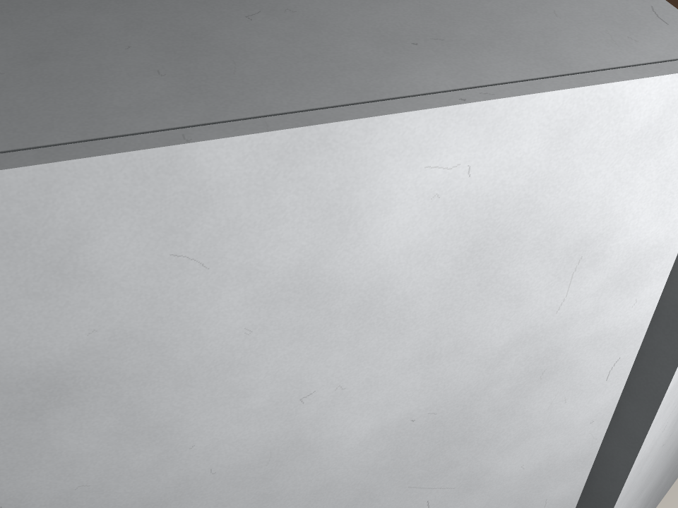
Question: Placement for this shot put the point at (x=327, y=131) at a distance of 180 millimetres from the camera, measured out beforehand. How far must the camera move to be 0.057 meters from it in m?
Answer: That comes to 0.123 meters.

